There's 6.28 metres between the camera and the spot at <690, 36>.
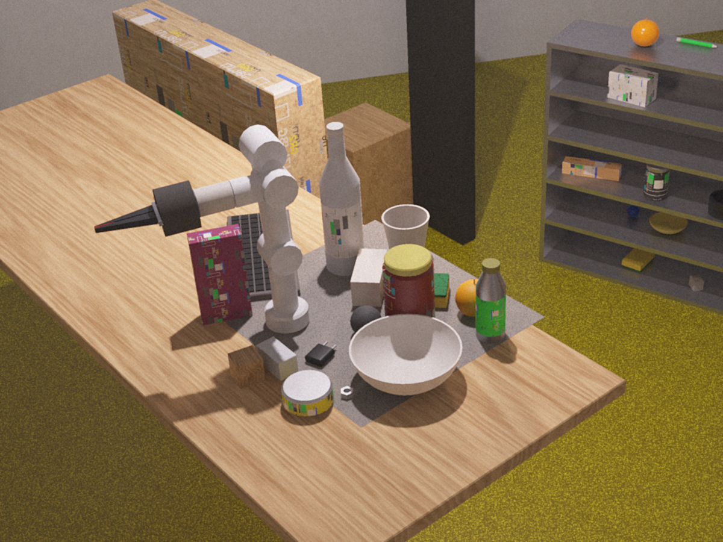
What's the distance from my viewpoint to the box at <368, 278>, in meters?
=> Approximately 2.48 metres.
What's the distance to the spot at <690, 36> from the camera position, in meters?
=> 6.28 metres.
